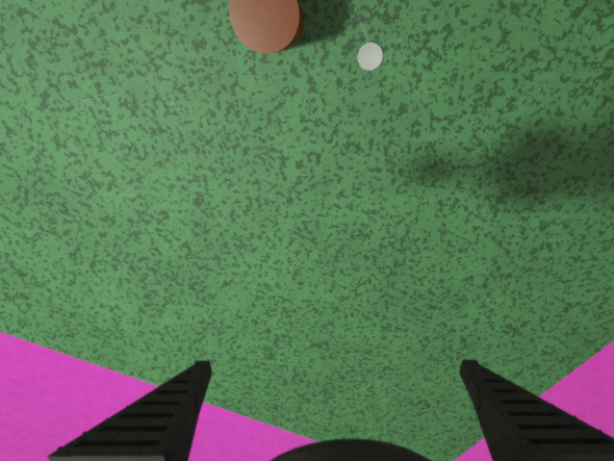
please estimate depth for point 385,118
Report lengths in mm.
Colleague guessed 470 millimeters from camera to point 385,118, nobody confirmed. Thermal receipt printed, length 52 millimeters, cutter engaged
347
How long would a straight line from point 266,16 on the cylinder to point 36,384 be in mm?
1992
